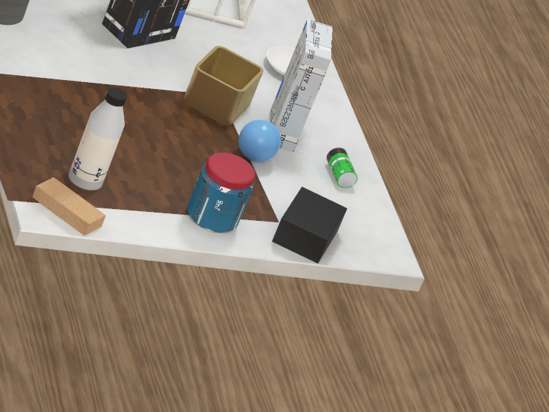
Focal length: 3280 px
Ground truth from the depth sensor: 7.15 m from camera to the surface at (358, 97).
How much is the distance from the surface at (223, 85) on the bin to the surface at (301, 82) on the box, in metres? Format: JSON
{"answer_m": 0.13}

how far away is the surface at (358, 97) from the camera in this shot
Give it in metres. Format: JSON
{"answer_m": 7.15}

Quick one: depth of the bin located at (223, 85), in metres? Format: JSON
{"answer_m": 5.09}

